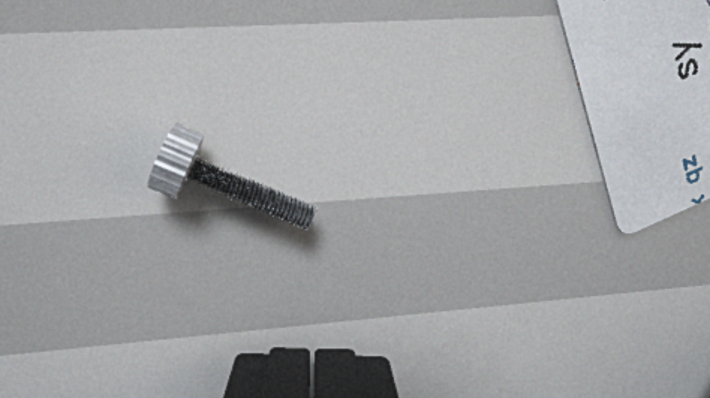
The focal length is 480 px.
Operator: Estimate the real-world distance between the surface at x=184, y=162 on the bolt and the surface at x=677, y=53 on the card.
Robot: approximately 3.8in
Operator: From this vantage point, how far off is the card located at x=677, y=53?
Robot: approximately 3.9in
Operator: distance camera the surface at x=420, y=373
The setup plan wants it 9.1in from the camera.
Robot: approximately 4.2in
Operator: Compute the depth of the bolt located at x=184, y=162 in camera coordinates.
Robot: approximately 2.9in
